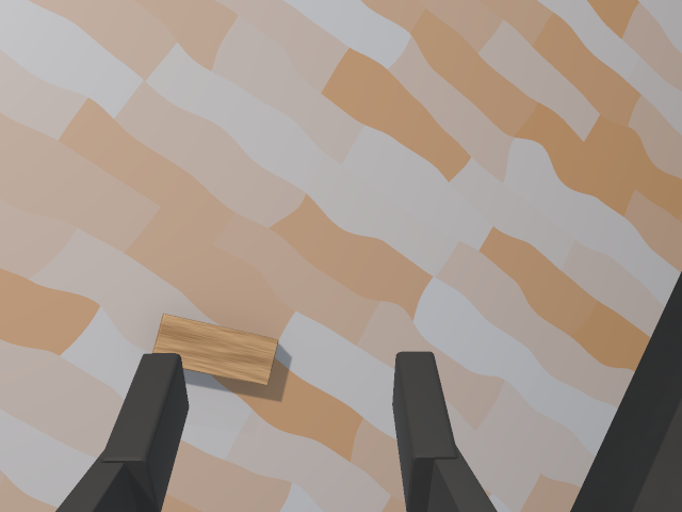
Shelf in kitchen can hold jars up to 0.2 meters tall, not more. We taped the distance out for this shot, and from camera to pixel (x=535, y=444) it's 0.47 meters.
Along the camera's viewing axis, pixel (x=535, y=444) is 0.47 meters out.
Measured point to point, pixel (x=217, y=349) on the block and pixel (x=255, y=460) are 0.082 meters apart.
